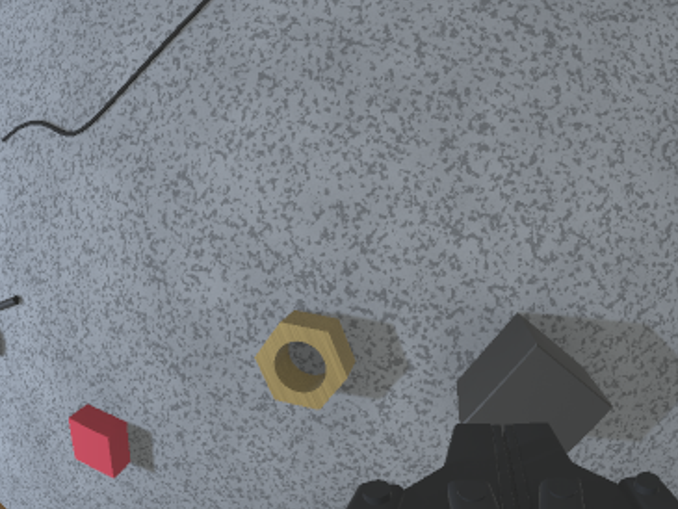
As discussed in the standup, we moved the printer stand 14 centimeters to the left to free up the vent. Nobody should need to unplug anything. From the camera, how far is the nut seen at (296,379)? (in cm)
20.5 centimeters
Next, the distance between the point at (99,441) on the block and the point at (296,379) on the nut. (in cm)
14.4 centimeters
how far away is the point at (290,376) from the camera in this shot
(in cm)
20.5 centimeters
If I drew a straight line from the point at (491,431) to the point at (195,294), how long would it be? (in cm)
18 centimeters
